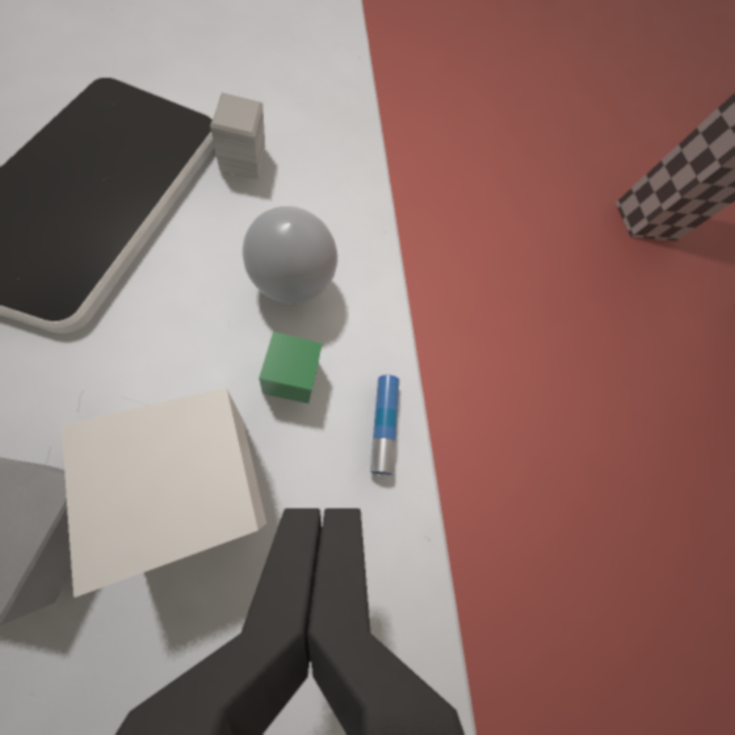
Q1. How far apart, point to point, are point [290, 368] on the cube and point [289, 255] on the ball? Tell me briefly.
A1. Approximately 4.6 centimetres.

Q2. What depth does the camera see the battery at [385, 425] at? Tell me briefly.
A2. Roughly 15.3 centimetres from the viewpoint.

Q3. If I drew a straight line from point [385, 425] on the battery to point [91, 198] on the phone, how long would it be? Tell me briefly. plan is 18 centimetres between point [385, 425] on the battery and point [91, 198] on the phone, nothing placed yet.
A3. About 17.5 centimetres.

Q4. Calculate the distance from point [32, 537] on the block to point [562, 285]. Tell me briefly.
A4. Close to 125.4 centimetres.

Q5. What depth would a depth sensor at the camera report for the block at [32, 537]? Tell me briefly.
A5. 10.2 centimetres from the camera.

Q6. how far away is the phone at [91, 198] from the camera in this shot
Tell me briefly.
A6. Roughly 16.5 centimetres from the viewpoint.

